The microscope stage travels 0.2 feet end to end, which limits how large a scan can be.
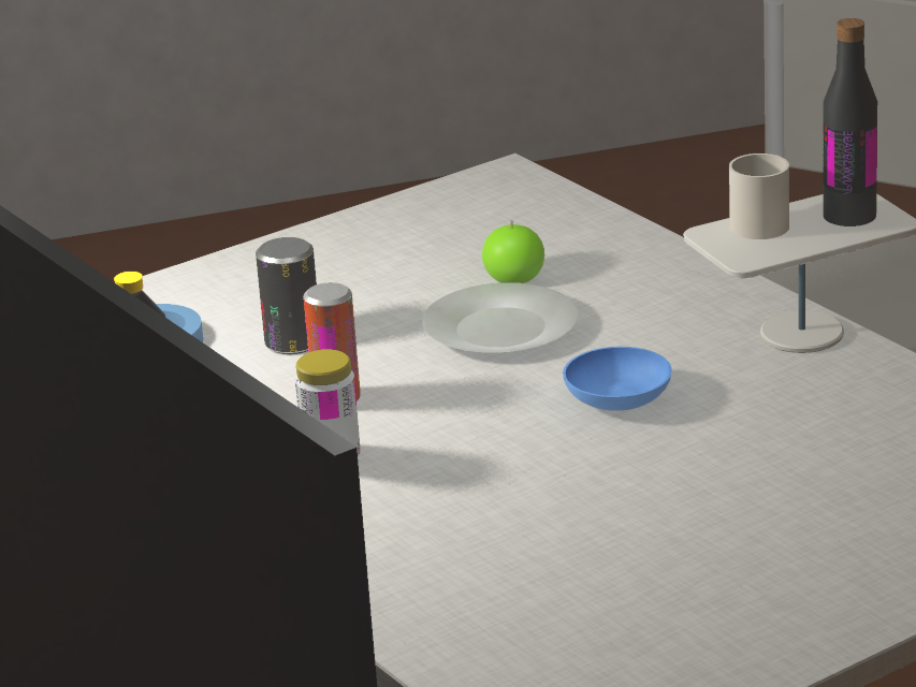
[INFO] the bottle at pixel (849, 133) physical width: 0.2 feet.
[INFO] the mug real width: 0.2 feet.
